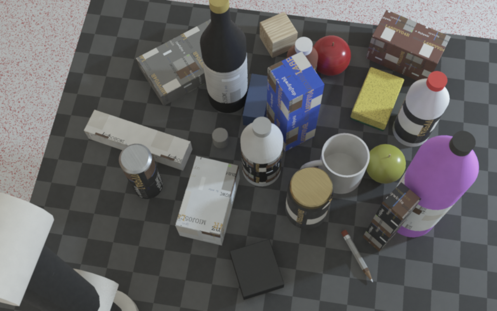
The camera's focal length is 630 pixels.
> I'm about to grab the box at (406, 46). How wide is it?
0.127 meters
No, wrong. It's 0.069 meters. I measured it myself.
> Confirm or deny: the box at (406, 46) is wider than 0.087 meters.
no
